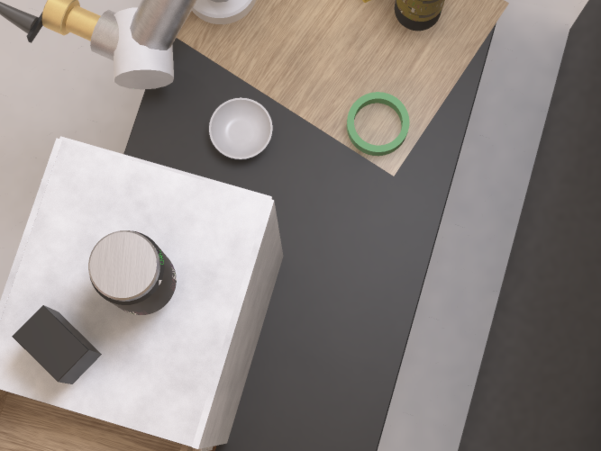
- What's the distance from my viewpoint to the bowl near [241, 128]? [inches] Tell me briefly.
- Roughly 65.3 in.
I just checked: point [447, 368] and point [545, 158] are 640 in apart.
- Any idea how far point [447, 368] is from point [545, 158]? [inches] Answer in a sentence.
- Roughly 20.3 in. The 640 in figure must have the wrong number or unit.
